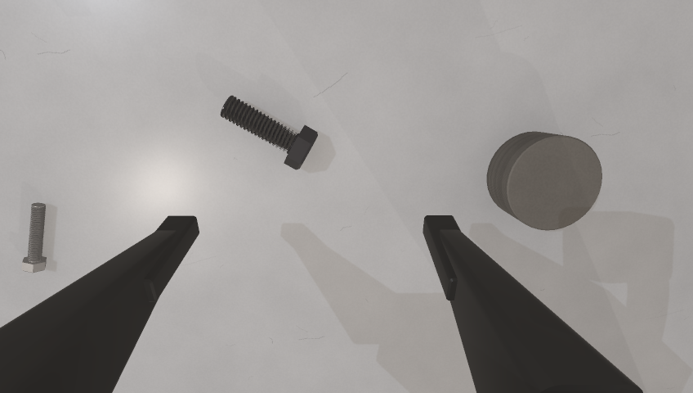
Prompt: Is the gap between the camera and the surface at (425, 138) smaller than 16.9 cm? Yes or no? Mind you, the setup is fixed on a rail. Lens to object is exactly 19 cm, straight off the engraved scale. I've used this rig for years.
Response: no

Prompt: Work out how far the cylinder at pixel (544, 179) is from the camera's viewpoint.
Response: around 17.2 cm

